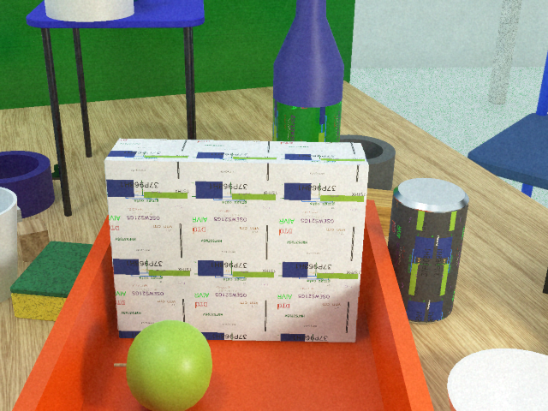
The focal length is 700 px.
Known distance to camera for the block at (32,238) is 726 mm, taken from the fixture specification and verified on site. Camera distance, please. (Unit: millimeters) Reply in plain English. I'll go with the given 726 mm.
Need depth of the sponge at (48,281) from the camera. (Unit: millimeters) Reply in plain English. 639 mm from the camera.
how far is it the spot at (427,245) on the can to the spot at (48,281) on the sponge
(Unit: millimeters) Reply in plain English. I get 342 mm.
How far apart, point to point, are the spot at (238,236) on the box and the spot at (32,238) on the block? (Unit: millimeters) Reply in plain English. Straight line: 271 mm.
